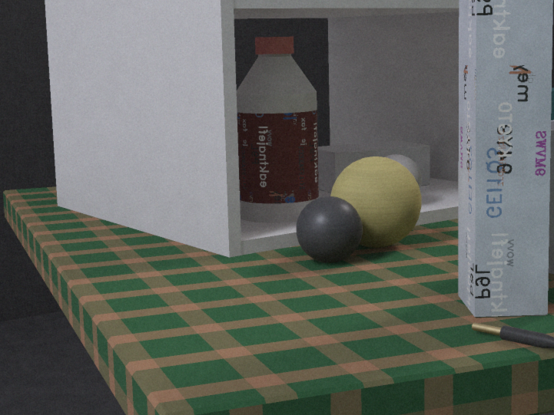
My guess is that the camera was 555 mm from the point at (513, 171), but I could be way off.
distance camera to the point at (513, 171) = 530 mm.
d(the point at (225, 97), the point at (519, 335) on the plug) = 289 mm.
